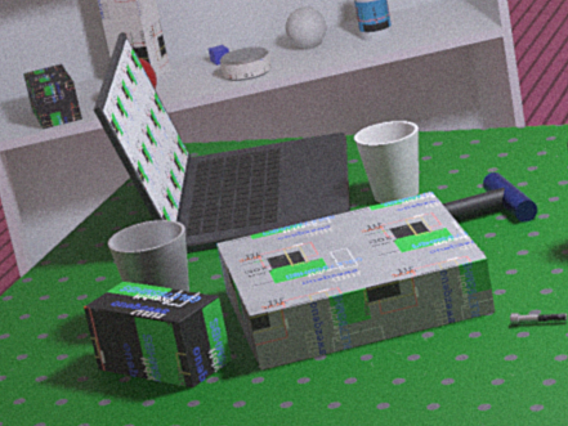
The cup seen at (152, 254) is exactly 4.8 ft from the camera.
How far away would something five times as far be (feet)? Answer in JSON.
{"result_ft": 24}
